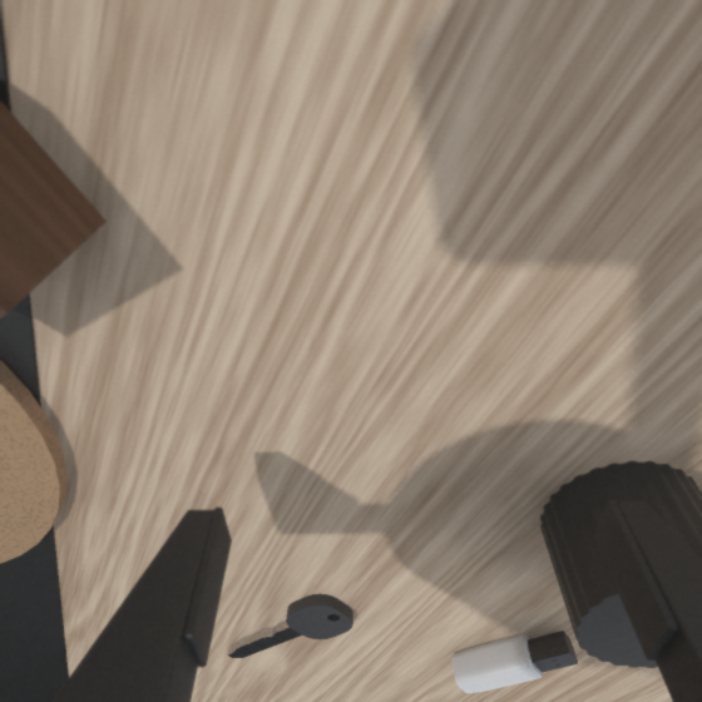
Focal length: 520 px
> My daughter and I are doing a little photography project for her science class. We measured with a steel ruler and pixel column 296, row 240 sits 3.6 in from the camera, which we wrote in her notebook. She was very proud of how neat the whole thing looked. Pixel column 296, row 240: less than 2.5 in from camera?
no
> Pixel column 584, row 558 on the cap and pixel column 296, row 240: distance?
3.6 in
